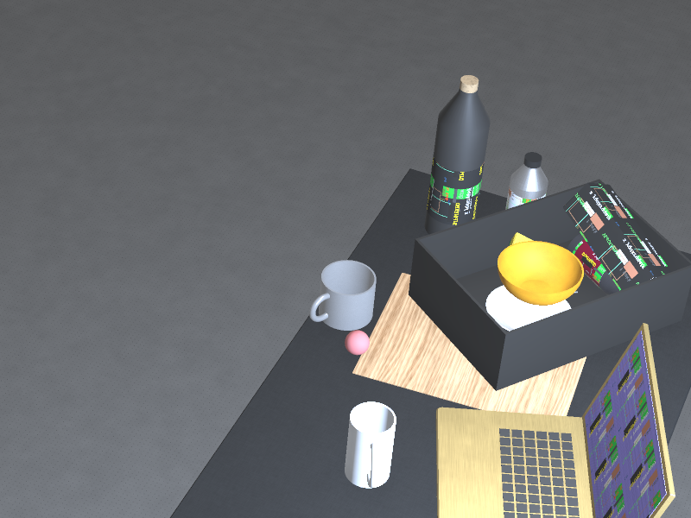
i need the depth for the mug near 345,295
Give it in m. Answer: 2.72 m
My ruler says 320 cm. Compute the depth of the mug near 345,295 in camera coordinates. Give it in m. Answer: 3.2 m
